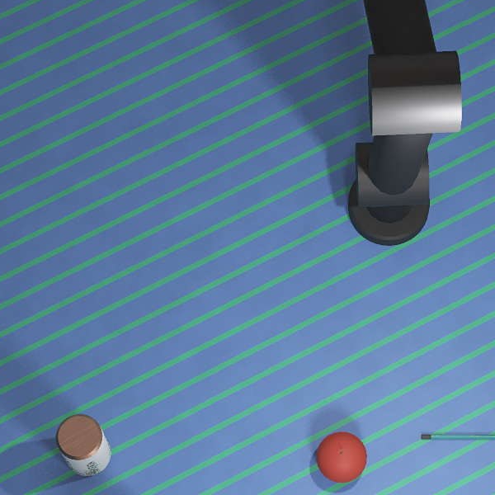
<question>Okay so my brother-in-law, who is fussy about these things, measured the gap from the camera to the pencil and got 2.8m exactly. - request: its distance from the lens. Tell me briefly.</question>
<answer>Relative to the camera, the pencil sits at a depth of 2.8m.</answer>
